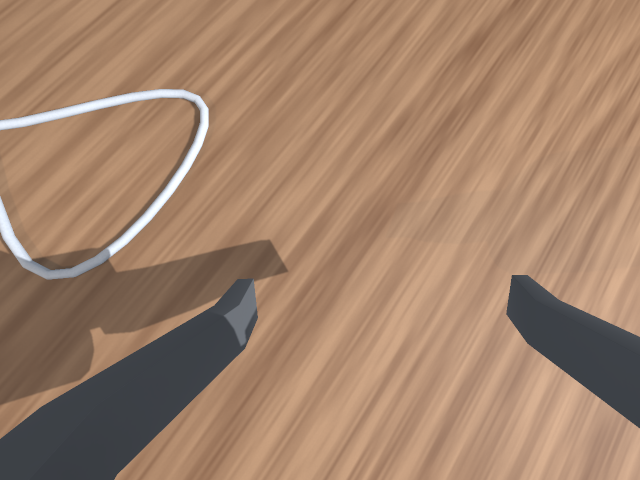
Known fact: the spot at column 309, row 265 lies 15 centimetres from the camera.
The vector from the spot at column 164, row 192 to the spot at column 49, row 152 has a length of 4.2 centimetres.
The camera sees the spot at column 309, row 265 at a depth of 15 centimetres.
